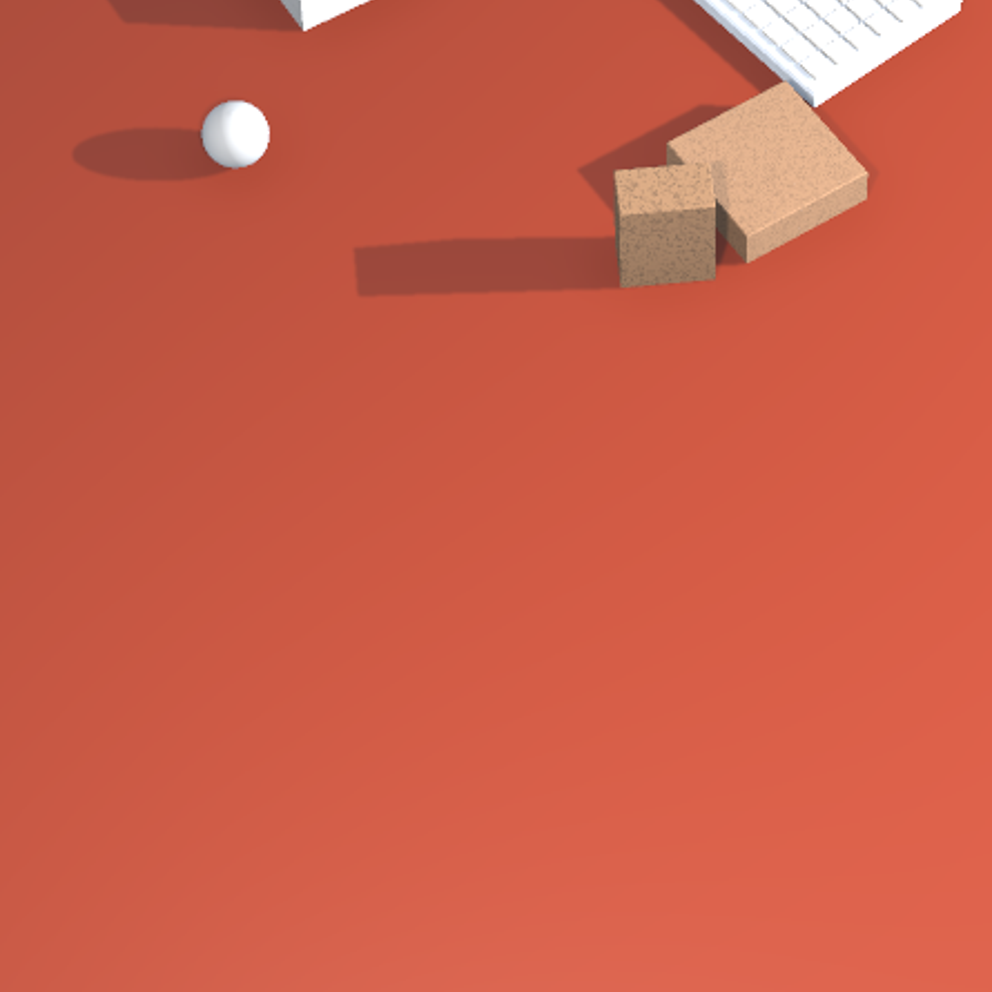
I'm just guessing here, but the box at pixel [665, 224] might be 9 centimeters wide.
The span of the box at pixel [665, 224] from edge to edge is 6 centimeters.
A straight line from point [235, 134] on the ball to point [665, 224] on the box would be 29 centimeters long.
